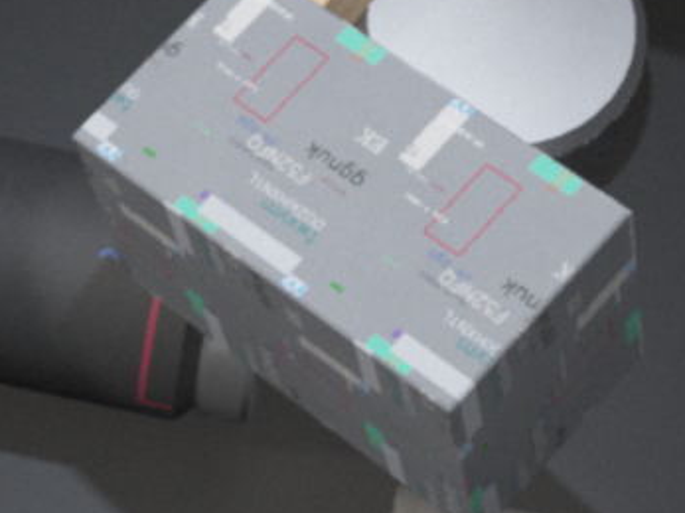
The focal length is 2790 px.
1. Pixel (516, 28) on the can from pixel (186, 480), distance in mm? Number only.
160
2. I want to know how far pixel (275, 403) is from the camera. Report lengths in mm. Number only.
796
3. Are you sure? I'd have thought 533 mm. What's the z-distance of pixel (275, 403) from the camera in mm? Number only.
796
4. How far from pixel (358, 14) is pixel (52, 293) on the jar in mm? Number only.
131
